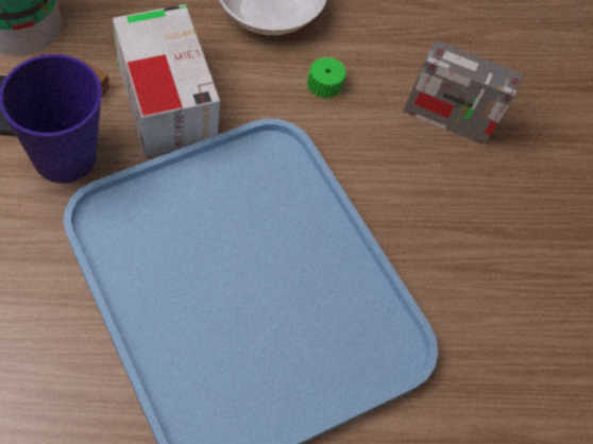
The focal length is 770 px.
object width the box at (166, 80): 8 centimetres
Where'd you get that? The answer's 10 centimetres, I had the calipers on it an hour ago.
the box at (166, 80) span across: 10 centimetres
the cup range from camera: 93.9 centimetres
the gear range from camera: 98.8 centimetres
